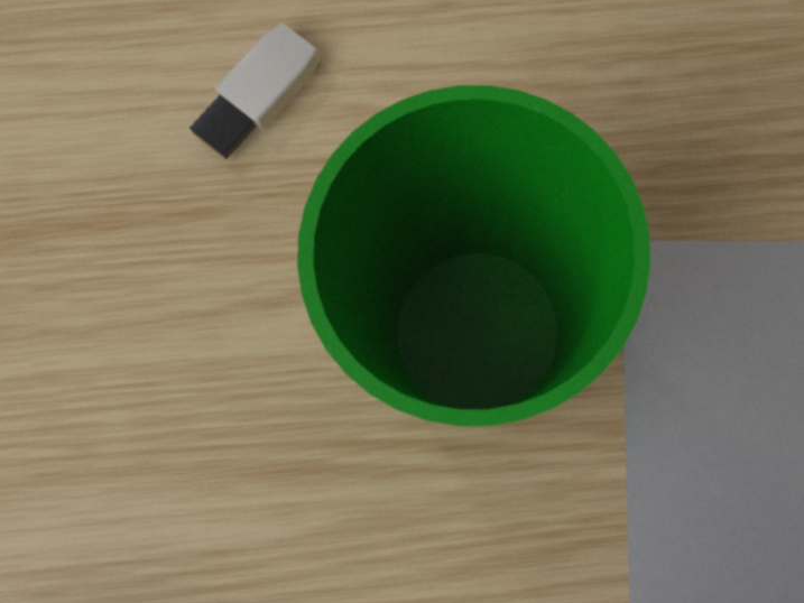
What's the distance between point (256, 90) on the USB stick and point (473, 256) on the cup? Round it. 7 cm
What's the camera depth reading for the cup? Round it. 31 cm
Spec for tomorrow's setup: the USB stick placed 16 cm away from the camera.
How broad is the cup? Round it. 7 cm
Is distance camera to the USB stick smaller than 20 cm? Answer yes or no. no
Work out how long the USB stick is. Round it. 4 cm
